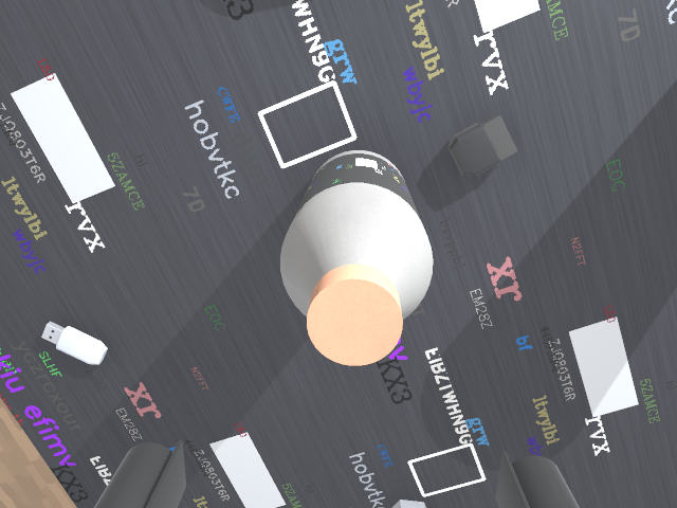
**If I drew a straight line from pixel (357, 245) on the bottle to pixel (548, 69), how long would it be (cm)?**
18.8 centimeters

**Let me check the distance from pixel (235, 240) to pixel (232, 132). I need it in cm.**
6.8 centimeters

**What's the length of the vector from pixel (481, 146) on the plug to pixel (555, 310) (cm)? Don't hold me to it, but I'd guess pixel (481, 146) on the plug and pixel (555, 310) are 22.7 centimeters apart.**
12.5 centimeters

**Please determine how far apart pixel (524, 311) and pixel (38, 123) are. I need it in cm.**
32.8 centimeters

